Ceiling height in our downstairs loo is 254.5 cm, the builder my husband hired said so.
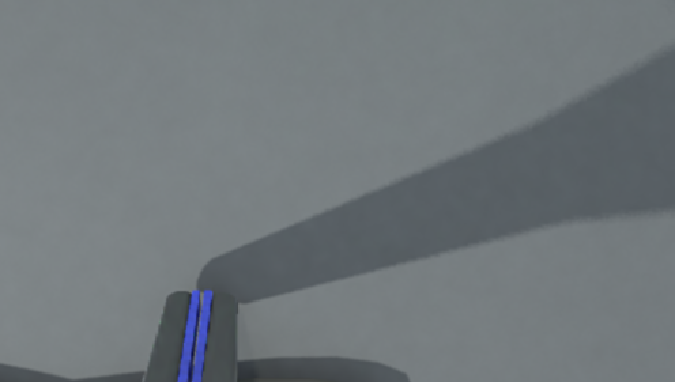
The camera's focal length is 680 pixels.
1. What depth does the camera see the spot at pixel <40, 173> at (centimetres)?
13.8 cm.
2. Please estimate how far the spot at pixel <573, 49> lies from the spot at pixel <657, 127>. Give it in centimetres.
2 cm.
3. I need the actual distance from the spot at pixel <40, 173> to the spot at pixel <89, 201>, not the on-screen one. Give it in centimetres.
1.3 cm.
